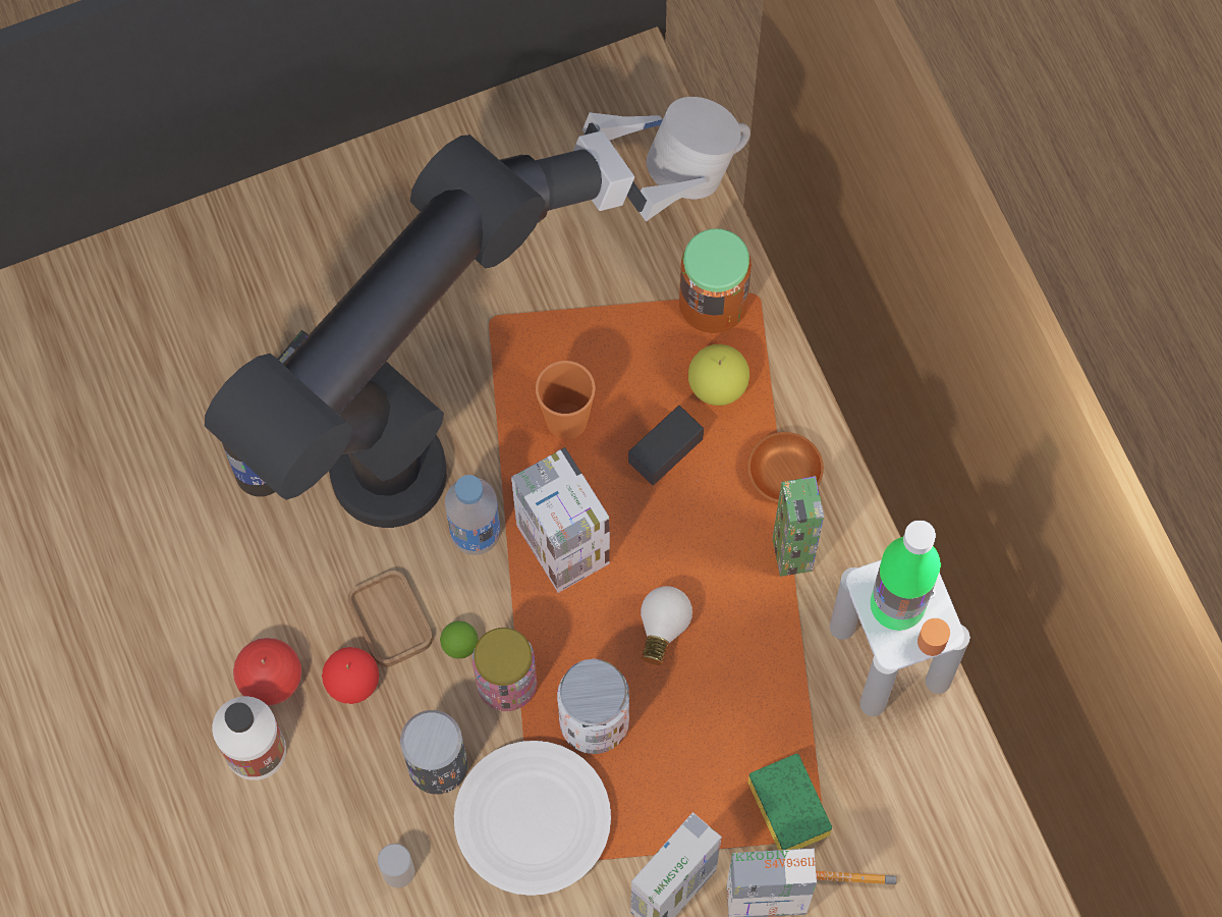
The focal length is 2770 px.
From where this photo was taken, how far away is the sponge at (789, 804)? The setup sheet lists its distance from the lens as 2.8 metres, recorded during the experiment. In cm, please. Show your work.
Depth = 280.0 cm (given)
There's nothing to calculate: the depth is 280.0 cm.
